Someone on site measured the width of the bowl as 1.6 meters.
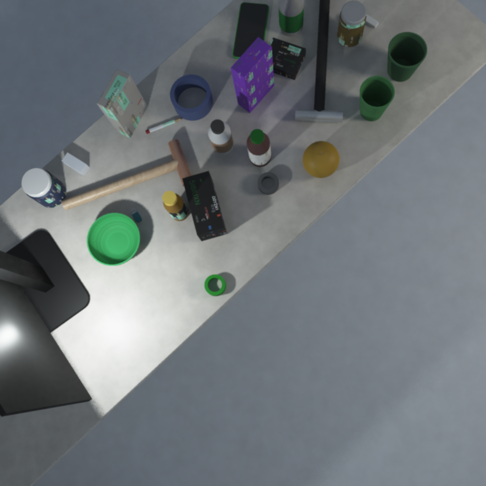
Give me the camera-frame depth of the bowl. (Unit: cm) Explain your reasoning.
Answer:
1.6 meters can't be right, so I'll go by the picture.
Physical size ≈ 12.0 cm
Edge pixels: (86, 239), (139, 239)
Size in pixels = 139 − 86 = 53 px
Focal length ≈ 620 px
Distance = focal length × physical size ÷ size in pixels = 620 × 12.0 ÷ 53 = 140.4 cm
